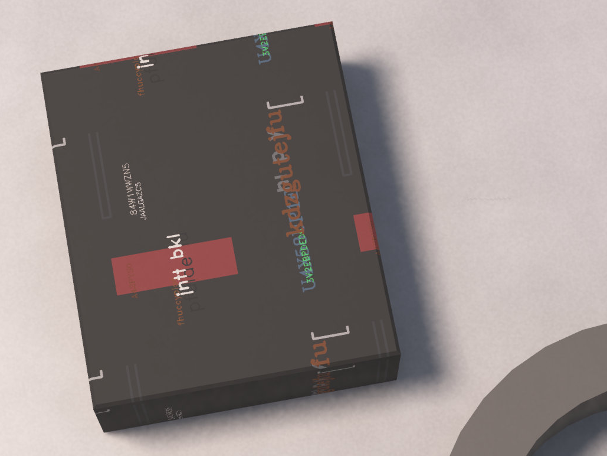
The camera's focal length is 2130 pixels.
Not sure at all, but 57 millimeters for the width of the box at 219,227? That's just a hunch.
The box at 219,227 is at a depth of 483 millimeters.
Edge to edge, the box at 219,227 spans 69 millimeters.
